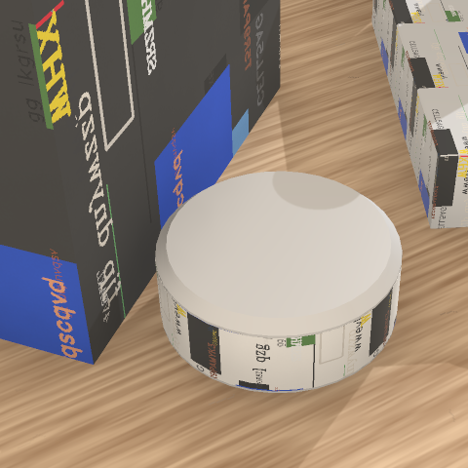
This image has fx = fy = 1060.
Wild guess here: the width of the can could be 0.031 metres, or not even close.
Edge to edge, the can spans 0.081 metres.
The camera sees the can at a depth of 0.346 metres.
